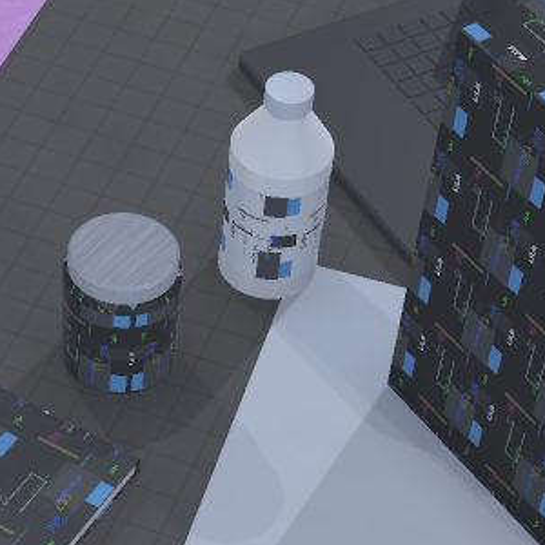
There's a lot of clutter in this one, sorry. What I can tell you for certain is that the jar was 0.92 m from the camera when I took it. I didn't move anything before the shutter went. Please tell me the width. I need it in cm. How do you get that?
Depth ≈ 92.0 cm (your figure)
Edge pixels: (61, 301), (179, 305)
Span in the image = sqrt((179 - 61)^2 + (305 - 301)^2) = 118 px
Focal length ≈ 2090 px
Physical span = depth * span in the image / focal length = 92.0 * 118 / 2090 = 5.2 cm
